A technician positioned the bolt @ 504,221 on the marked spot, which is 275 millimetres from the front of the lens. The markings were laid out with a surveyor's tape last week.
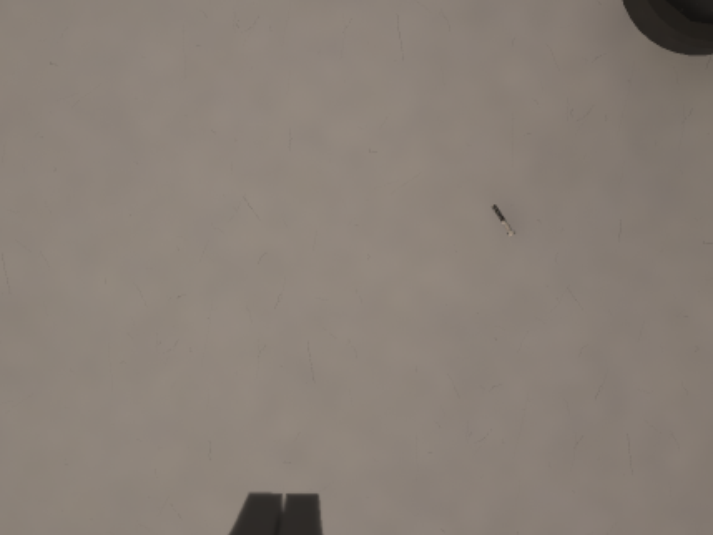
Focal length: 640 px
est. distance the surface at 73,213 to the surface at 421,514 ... 211 millimetres
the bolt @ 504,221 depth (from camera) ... 275 millimetres
